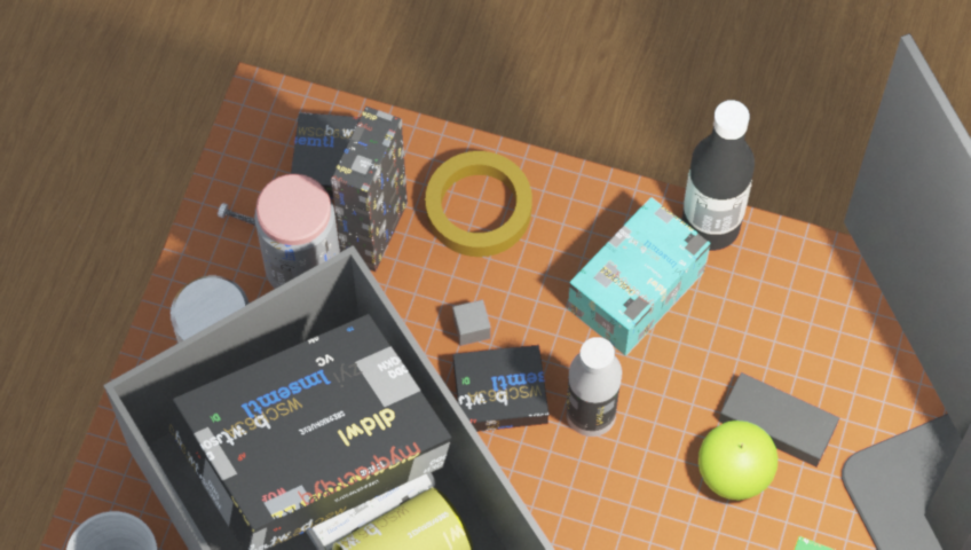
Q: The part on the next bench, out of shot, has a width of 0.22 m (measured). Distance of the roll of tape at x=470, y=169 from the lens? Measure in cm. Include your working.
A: Real size ≈ 10.5 cm
Opposite edges: (426, 203), (531, 203)
Apparent size = 531 − 426 = 105 px
Focal length ≈ 2440 px
Depth = focal length × real size / apparent size = 2440 × 10.5 / 105 = 244.0 cm
